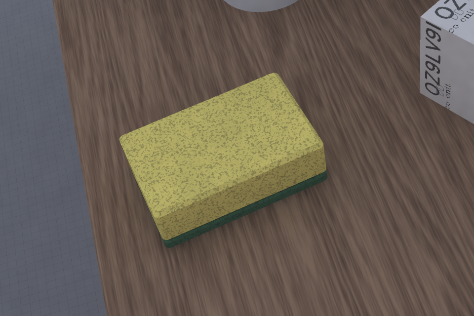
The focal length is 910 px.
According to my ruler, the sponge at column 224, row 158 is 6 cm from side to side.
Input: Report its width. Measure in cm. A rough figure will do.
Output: 6 cm, going by the figure you gave.
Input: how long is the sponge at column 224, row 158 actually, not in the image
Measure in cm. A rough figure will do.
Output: It's 9 cm long.
